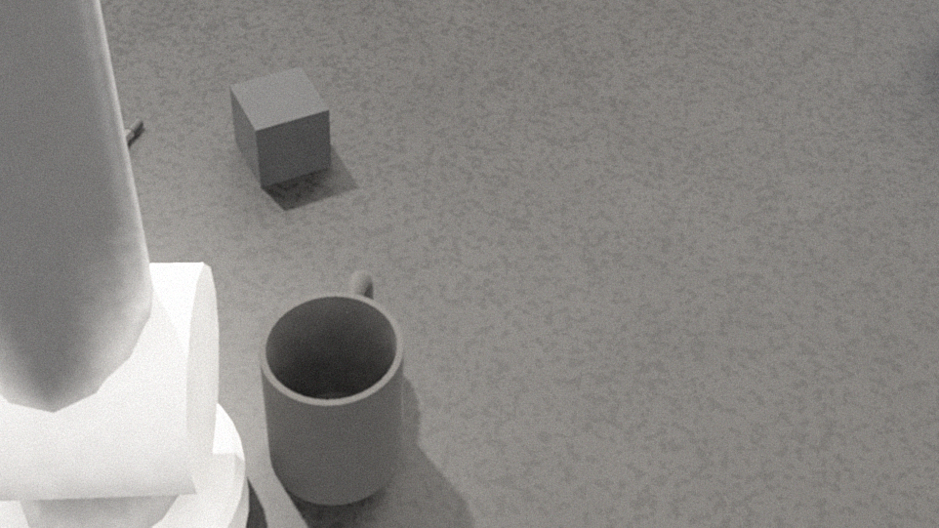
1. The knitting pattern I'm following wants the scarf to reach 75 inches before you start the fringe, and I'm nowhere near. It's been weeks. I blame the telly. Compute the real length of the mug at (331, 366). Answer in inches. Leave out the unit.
4
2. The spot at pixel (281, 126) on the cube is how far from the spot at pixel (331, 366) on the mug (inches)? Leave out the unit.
7
